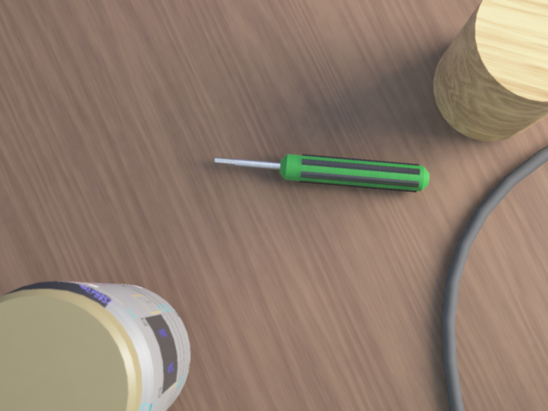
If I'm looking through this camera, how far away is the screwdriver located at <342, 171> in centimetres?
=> Depth: 36.6 centimeters.
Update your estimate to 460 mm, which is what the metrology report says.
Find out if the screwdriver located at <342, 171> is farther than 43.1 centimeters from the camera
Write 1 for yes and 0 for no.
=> 1
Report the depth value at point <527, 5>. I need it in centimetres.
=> Depth: 38.3 centimeters.
